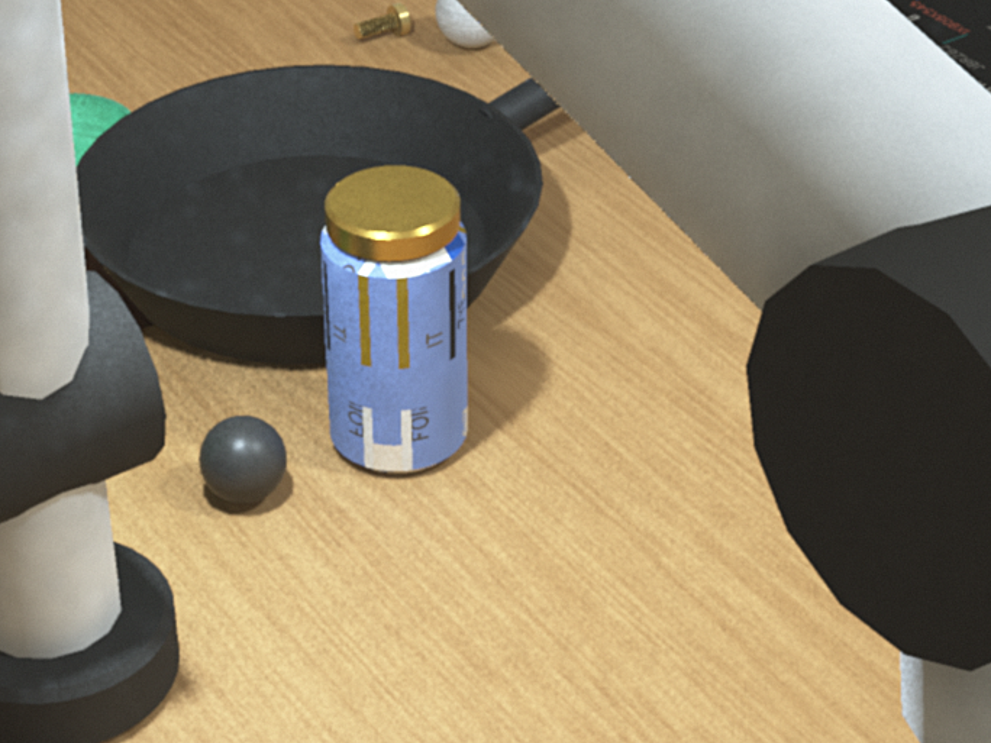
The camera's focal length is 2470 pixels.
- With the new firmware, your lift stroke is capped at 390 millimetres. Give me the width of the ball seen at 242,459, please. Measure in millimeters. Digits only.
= 39
